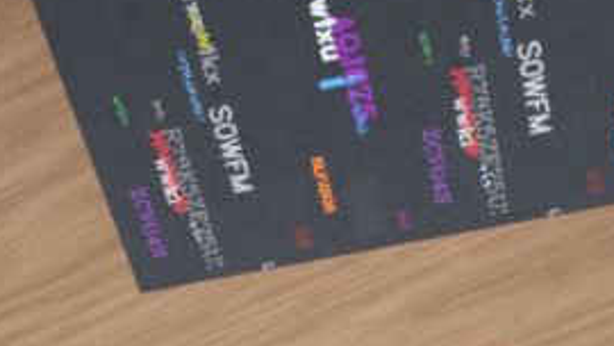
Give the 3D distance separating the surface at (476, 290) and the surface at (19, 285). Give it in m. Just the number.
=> 0.154
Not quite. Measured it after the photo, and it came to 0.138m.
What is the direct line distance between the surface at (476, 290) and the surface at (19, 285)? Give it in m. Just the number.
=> 0.138
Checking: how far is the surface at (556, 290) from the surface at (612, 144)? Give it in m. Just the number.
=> 0.052
